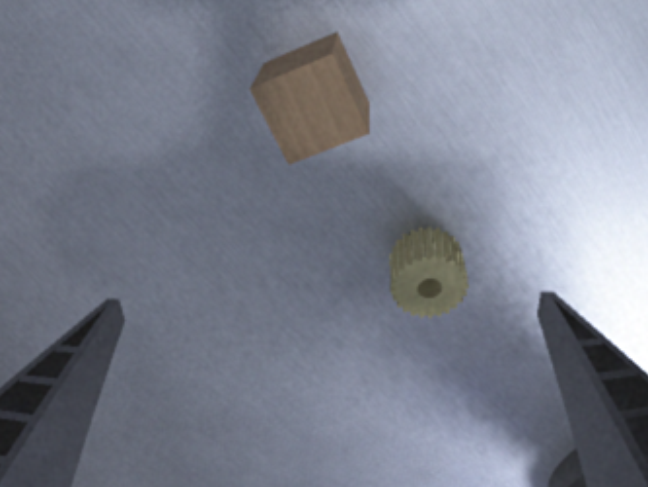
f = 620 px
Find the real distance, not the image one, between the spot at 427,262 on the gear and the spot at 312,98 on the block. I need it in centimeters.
7
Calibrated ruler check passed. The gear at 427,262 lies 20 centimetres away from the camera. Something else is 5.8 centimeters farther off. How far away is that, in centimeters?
25.8
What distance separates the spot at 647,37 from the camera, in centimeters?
17
